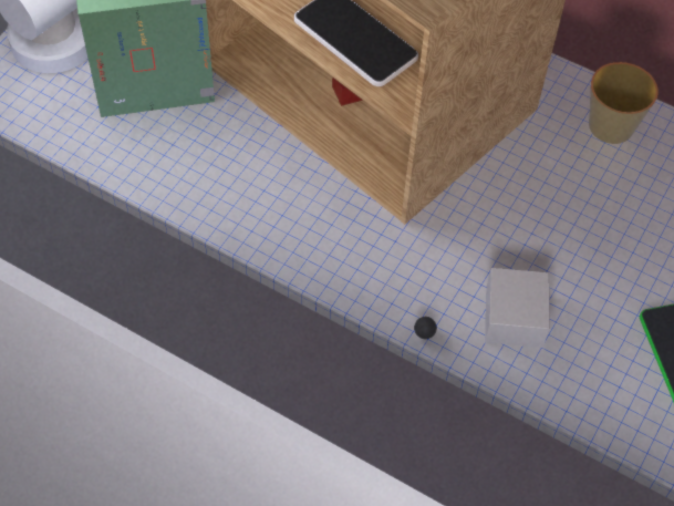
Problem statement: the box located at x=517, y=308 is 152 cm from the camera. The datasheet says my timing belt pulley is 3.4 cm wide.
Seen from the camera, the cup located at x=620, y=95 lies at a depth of 174 cm.
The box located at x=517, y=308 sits 152 cm from the camera.
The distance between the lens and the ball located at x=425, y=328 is 153 cm.
